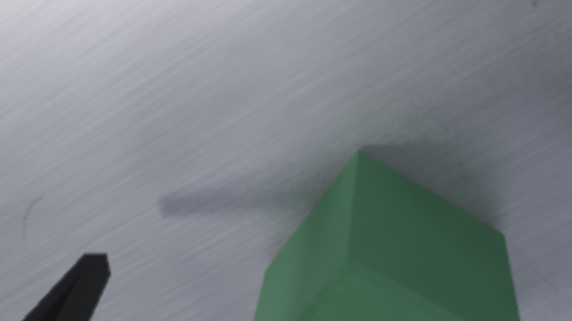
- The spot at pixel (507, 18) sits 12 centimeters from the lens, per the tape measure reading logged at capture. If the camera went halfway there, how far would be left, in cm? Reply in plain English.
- Going by the figure you gave, it's 6 cm.
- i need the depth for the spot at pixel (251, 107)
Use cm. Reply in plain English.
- The camera sees the spot at pixel (251, 107) at a depth of 13.4 cm.
